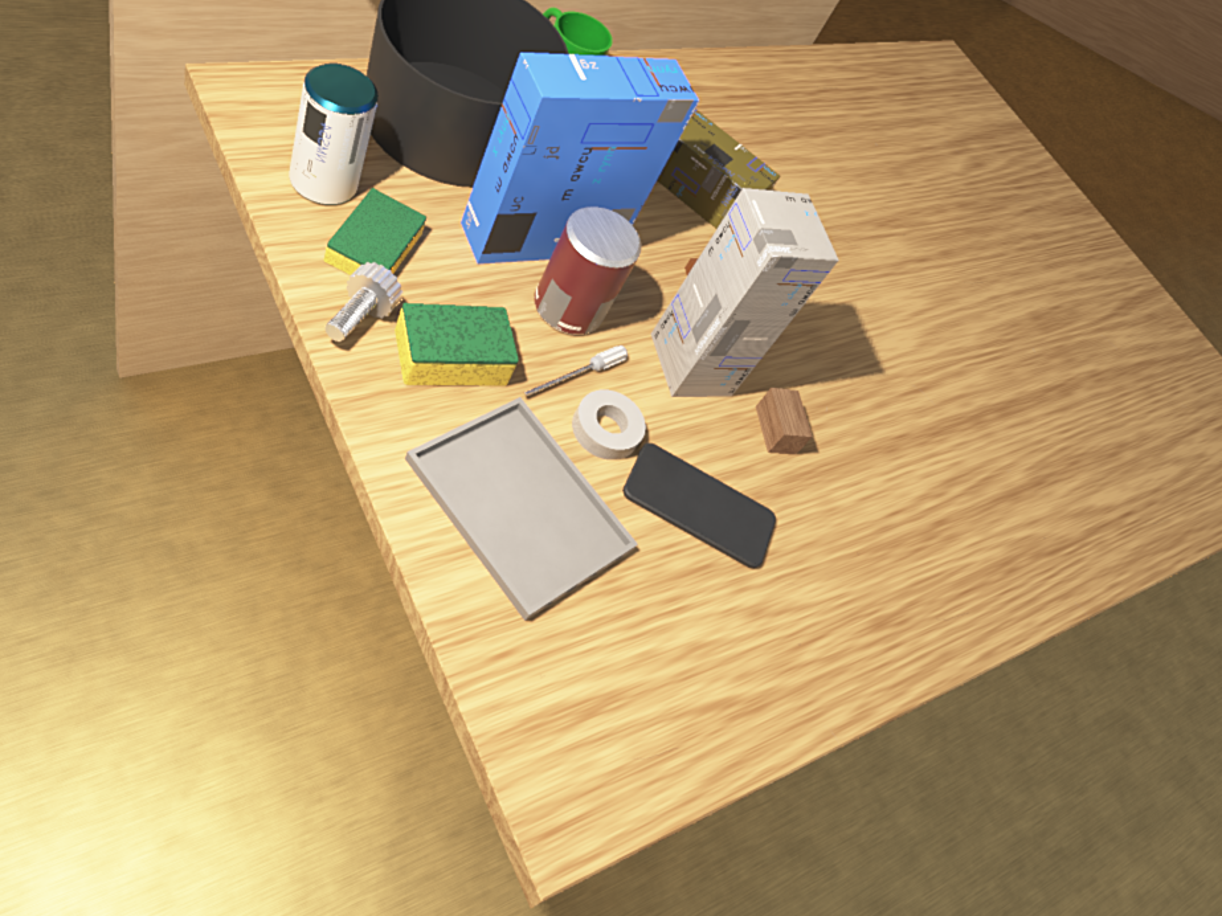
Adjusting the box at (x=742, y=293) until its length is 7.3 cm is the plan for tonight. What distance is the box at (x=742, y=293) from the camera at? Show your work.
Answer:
True size ≈ 22.5 cm
Endpoints: (681, 396), (808, 196)
Size in the image = √((808 - 681)² + (396 - 196)²) = 237 px
Focal length ≈ 1040 px
Depth = focal length · true size / size in the image = 1040 · 22.5 / 237 = 98.7 cm
